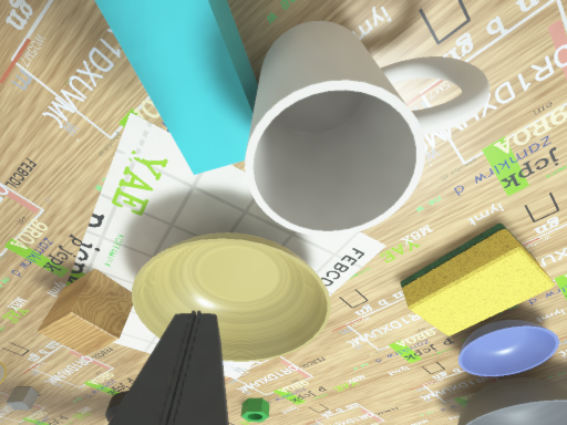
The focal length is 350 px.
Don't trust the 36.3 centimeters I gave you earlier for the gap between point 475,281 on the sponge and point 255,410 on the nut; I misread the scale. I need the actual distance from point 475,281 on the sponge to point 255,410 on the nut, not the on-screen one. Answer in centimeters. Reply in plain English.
Roughly 32.5 cm in a straight line.
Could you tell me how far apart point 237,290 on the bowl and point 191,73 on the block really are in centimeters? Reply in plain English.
That's roughly 20.6 cm.
